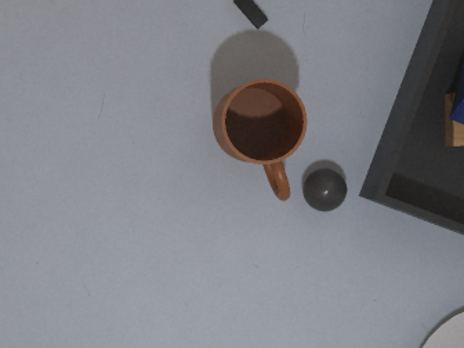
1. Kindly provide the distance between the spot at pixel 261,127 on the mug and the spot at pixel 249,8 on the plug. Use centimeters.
~10.8 cm
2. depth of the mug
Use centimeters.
~117 cm
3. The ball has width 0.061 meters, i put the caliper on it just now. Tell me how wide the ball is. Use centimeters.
6.1 cm
